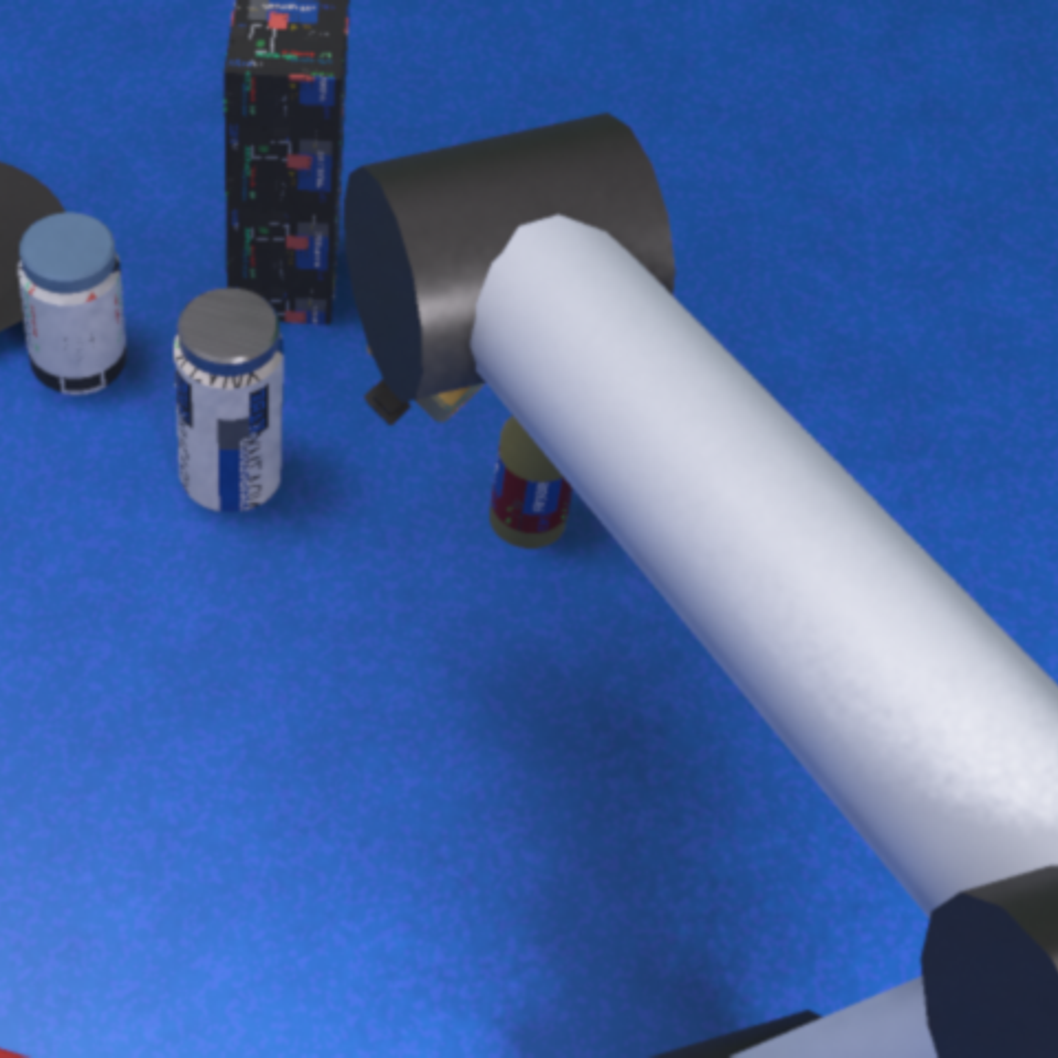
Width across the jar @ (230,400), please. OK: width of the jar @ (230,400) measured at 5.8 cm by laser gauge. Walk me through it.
Actual span = 5.8 cm, as given
There's nothing to calculate: the width is 5.8 cm.
